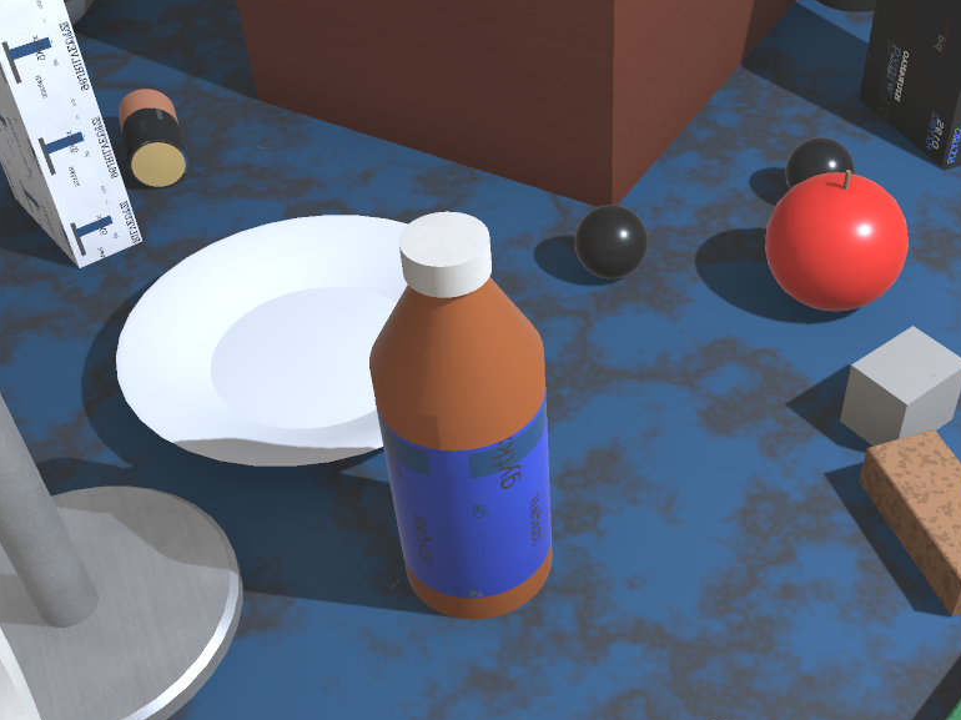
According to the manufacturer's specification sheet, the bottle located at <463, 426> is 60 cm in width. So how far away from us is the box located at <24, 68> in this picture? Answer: 577mm
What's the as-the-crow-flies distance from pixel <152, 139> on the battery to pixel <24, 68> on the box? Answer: 114mm
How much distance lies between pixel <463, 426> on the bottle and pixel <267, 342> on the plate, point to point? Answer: 233mm
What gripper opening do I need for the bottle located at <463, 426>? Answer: About 60mm, going by the photo. Is 60 cm a typo?
